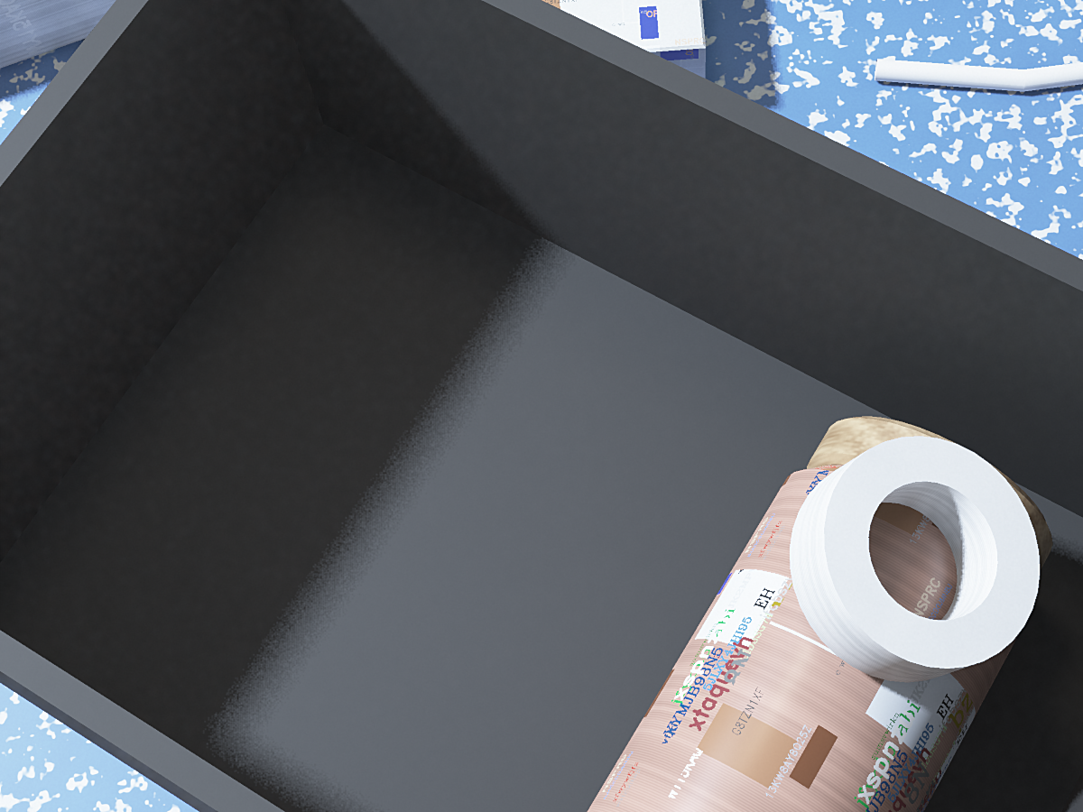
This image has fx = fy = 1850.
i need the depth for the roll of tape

0.429 m

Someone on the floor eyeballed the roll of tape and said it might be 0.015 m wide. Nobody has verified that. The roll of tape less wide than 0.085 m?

yes

